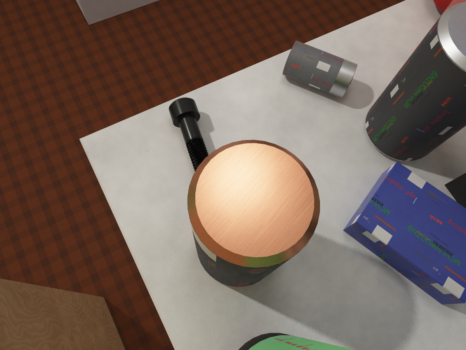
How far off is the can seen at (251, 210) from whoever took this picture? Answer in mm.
Roughly 167 mm.
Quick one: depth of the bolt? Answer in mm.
Roughly 297 mm.
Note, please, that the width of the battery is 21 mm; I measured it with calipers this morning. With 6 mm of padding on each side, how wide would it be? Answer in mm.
33 mm.
